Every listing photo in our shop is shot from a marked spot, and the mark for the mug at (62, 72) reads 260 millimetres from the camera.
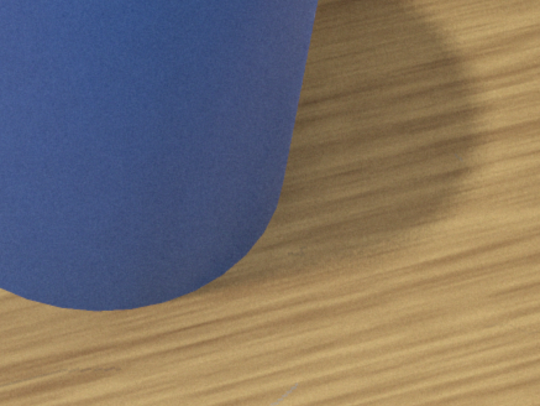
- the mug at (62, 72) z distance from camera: 260 millimetres.
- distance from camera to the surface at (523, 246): 324 millimetres.
